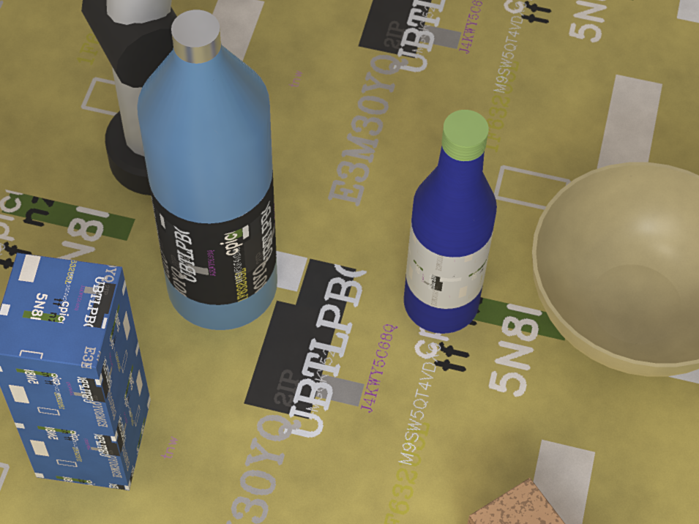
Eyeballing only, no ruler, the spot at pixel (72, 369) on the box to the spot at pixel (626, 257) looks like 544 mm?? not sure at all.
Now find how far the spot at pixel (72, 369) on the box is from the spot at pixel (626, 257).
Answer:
484 mm
